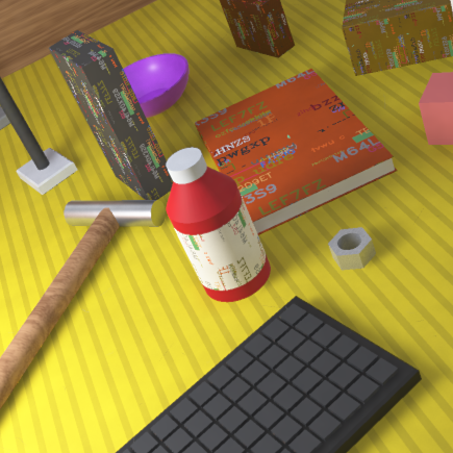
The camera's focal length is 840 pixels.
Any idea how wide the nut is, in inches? 1.3
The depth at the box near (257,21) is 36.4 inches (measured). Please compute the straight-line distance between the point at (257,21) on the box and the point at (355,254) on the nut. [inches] 15.1
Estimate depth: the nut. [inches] 24.8
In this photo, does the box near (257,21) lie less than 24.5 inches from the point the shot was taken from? no
